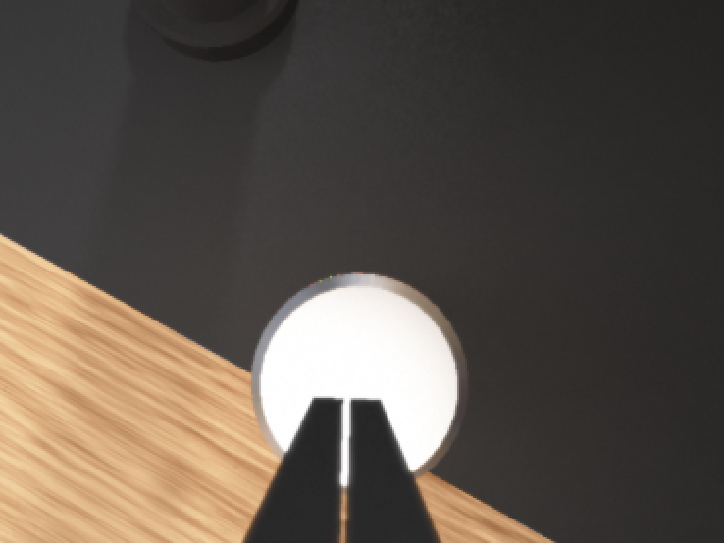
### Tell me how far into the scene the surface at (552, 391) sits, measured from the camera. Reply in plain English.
The surface at (552, 391) is at a depth of 29.2 cm.

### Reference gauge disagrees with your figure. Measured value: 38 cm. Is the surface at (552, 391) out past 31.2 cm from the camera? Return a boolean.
true

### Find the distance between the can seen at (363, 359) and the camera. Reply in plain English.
The range from the camera to the can seen at (363, 359) is 22.2 cm.

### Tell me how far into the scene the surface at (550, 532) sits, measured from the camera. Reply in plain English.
The surface at (550, 532) sits 37.7 cm from the camera.

